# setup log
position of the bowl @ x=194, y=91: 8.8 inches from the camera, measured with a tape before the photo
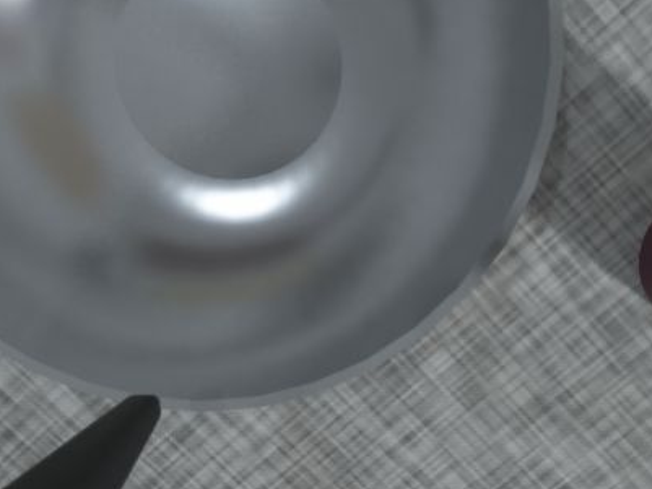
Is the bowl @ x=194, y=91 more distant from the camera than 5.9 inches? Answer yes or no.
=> yes
